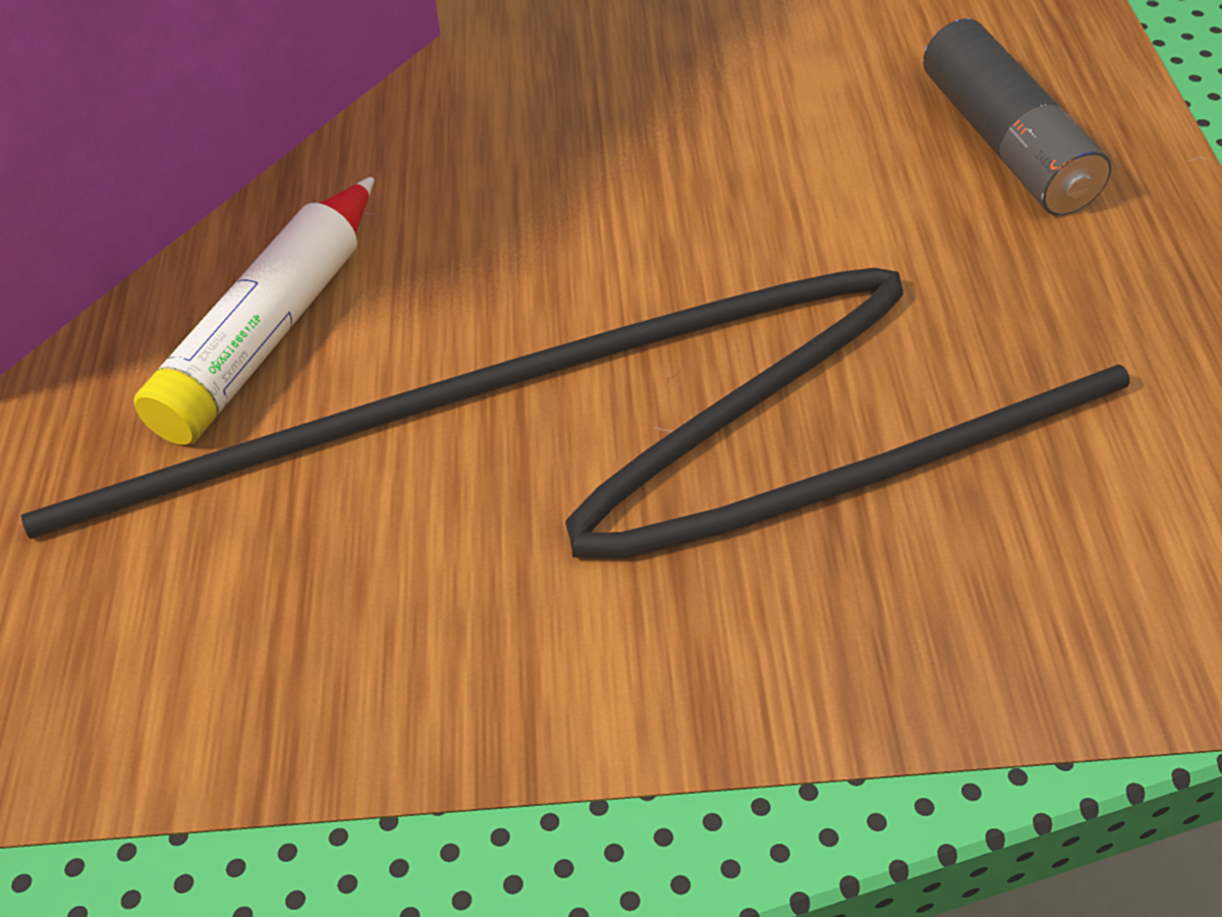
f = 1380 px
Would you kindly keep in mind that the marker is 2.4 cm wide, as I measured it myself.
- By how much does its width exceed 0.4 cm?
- 2 cm
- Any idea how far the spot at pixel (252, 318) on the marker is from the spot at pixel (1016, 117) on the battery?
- About 29.1 cm
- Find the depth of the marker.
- About 47 cm
